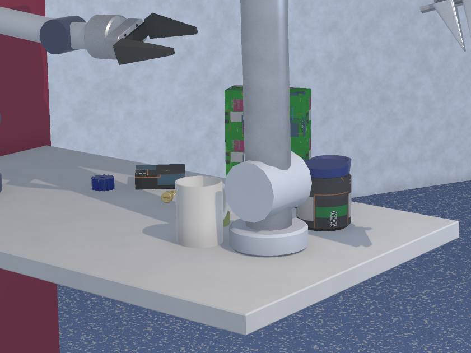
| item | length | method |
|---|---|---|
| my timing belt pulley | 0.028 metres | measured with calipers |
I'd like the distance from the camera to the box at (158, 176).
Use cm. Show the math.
True span ≈ 9.0 cm
Endpoints: (134, 177), (185, 176)
Apparent span = sqrt((185 - 134)^2 + (177 - 176)^2) = 51 px
Focal length ≈ 1320 px
Depth = focal length * true span / apparent span = 1320 * 9.0 / 51 = 232.9 cm
